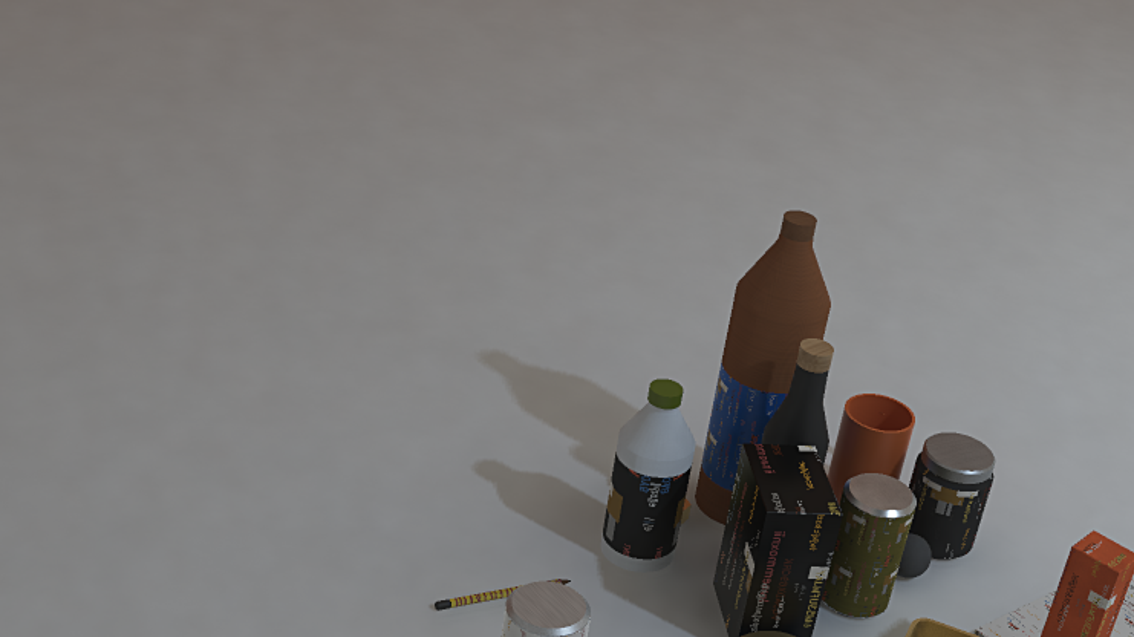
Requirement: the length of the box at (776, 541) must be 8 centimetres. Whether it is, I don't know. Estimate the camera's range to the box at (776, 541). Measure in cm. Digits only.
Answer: 148
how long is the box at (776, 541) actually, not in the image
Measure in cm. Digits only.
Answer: 16
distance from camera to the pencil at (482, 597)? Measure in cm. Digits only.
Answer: 155
